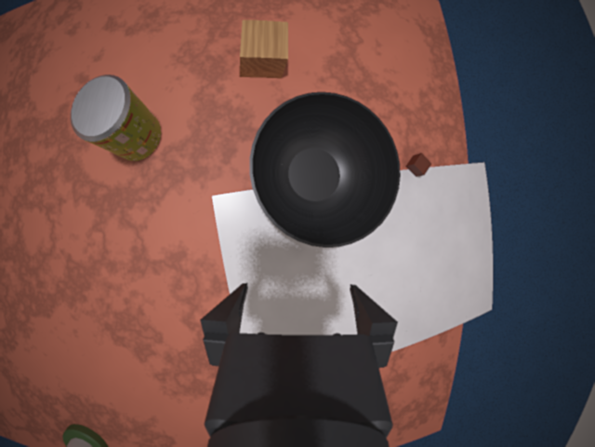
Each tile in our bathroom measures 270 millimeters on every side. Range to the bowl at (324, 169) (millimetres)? 367 millimeters
